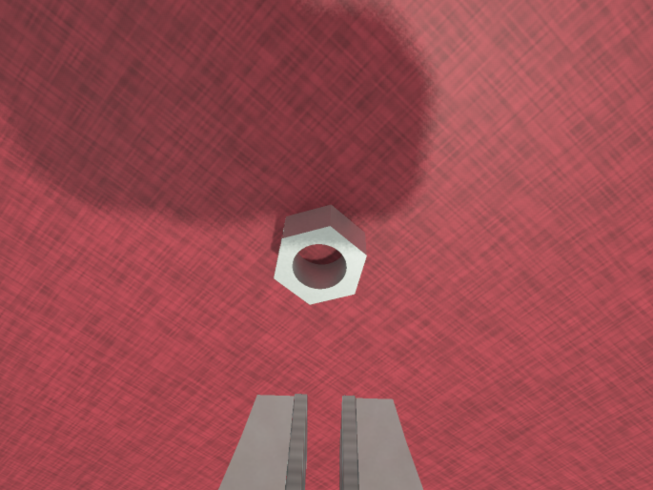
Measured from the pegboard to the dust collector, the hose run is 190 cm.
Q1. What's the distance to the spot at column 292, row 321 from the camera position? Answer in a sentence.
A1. The camera is 19.3 cm from the spot at column 292, row 321.

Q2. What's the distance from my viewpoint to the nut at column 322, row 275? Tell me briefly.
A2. Close to 17.4 cm.

